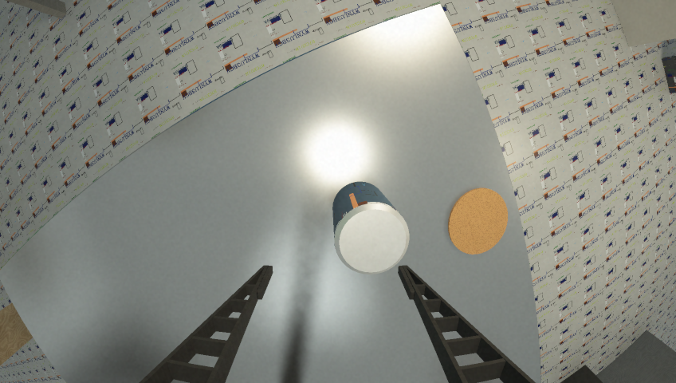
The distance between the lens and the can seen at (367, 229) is 0.254 m.
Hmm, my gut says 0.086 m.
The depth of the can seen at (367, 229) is 0.254 m.
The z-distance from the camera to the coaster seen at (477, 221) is 0.381 m.
